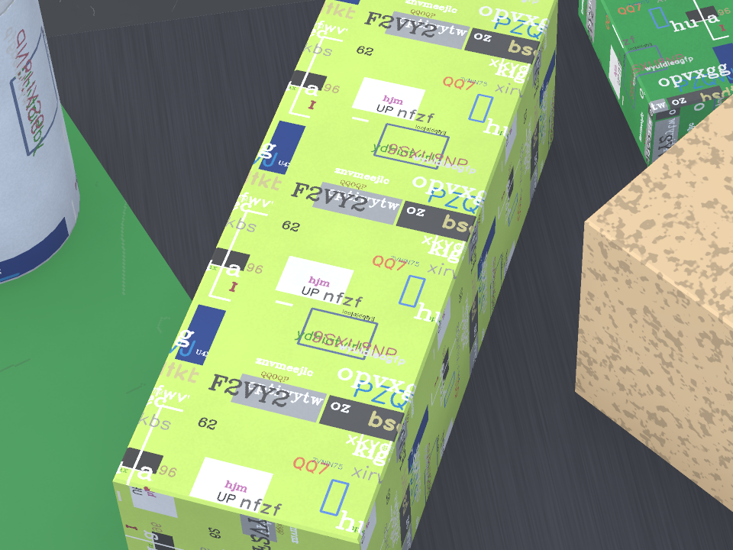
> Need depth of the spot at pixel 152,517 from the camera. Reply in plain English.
Measured from the camera, the spot at pixel 152,517 is 0.66 meters away.
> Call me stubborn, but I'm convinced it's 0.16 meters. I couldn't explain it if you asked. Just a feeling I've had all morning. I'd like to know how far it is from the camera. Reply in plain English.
The camera sees the spot at pixel 152,517 at a depth of 0.66 meters.
